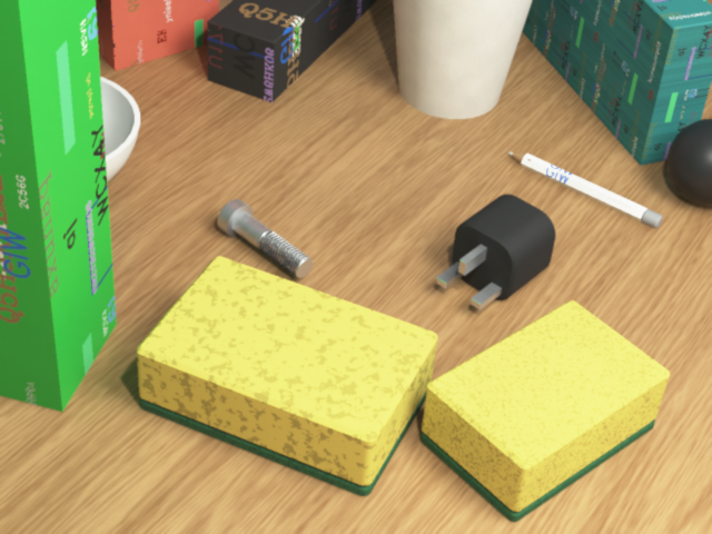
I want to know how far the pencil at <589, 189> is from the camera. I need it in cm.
76.2 centimeters
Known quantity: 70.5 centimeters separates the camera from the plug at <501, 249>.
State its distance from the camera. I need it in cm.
70.5 centimeters
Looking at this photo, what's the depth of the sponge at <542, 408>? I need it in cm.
61.6 centimeters
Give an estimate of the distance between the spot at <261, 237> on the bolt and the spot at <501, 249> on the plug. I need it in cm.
12.8 centimeters
